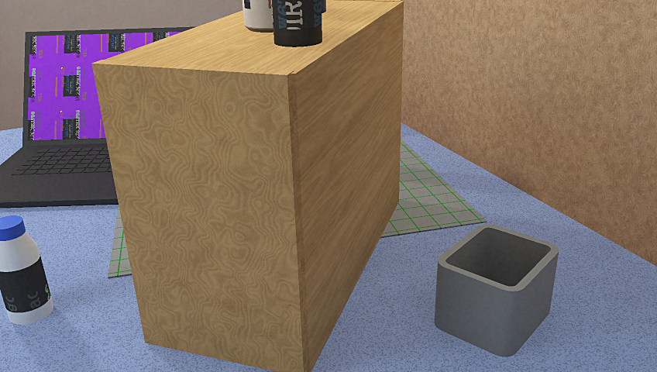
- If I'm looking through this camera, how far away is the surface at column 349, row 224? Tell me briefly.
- That's 62.4 centimetres.
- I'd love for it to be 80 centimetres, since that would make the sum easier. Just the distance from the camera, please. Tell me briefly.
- 62.4 centimetres.
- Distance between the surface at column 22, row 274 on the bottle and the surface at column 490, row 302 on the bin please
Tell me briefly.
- About 46.2 centimetres.
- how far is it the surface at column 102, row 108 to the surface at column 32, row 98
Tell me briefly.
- Just about 69.7 centimetres.
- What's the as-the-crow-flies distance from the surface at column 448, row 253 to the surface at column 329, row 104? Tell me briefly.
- That's roughly 19.7 centimetres.
